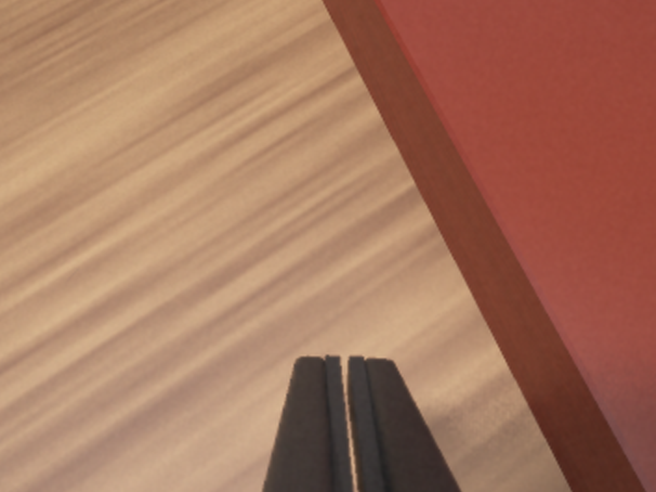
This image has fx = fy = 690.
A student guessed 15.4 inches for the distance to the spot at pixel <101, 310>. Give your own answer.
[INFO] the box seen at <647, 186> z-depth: 4.5 inches
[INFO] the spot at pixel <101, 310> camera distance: 5.3 inches
